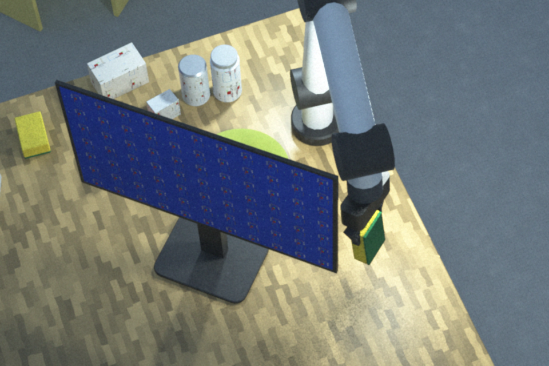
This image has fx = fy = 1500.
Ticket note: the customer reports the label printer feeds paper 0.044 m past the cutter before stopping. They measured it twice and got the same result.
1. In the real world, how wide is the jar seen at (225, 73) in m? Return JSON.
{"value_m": 0.07}
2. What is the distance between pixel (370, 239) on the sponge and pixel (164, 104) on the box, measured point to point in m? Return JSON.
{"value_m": 0.66}
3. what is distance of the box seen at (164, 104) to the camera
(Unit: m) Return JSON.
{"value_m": 3.46}
